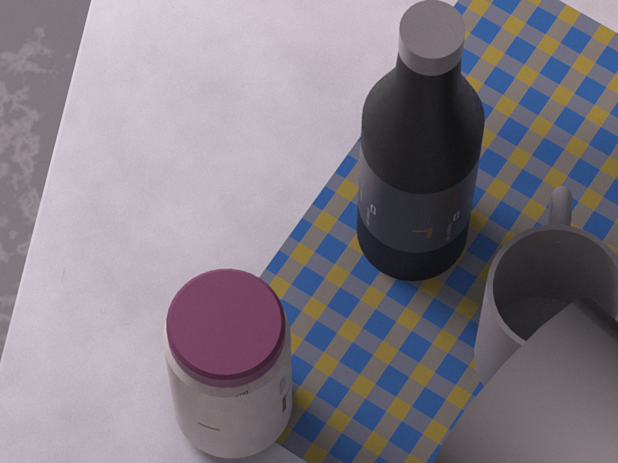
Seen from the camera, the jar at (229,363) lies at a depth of 1.13 m.
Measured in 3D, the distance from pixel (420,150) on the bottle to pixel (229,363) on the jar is 0.14 m.
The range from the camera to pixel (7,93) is 2.15 m.
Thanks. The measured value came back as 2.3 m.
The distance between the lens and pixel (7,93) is 2.3 m.
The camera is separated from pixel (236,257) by 1.37 m.
